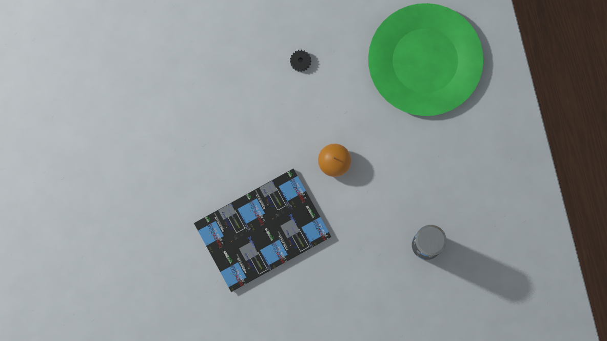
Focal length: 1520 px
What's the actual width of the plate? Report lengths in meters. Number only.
0.21
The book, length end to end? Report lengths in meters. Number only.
0.2
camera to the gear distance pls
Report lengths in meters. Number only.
2.77
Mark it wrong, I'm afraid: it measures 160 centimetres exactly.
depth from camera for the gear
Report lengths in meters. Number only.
1.6
